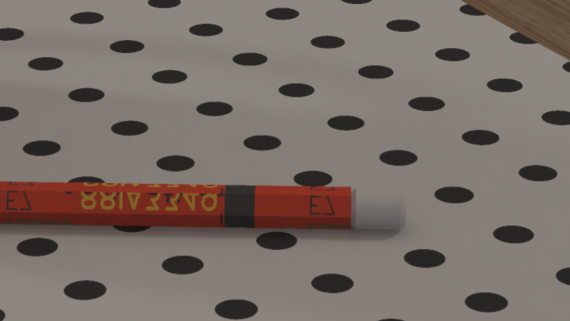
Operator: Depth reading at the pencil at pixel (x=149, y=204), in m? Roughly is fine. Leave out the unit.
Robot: 0.5
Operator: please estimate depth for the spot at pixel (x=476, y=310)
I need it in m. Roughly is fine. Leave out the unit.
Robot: 0.48
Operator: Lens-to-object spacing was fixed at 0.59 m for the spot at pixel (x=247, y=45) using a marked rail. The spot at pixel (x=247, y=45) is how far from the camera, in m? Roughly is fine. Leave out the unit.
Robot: 0.59
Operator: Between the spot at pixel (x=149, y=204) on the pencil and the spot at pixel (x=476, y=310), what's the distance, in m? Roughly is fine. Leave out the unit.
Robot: 0.07
